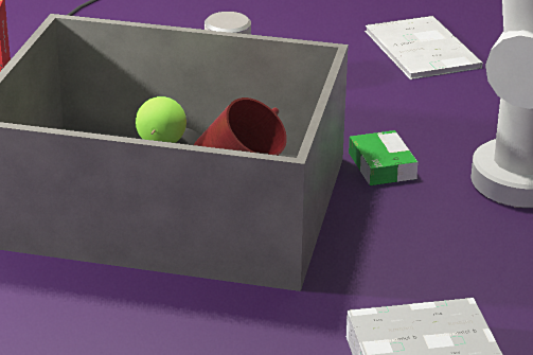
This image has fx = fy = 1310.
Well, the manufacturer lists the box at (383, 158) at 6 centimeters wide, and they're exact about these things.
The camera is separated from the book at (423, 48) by 162 centimeters.
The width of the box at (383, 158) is 6 centimeters.
